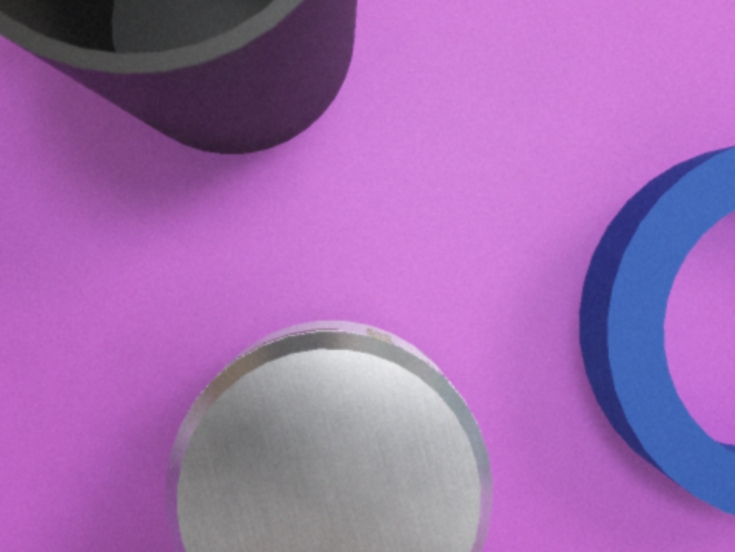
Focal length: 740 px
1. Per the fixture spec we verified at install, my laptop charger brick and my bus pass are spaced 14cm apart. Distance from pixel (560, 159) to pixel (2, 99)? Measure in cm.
16.6
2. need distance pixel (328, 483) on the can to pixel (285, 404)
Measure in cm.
2.3
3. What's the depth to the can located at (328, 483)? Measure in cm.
18.9
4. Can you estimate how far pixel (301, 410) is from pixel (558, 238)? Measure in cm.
9.4
